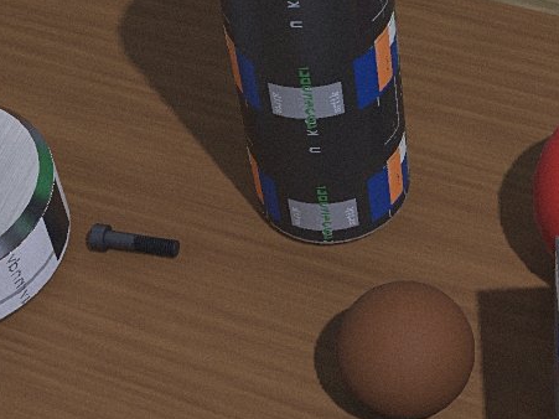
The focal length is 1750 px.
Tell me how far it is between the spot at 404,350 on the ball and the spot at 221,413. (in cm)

7

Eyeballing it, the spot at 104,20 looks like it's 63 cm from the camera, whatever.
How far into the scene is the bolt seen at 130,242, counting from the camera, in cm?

59

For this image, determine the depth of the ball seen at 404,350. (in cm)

51

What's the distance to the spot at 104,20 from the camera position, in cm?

68

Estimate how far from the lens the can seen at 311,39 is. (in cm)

52

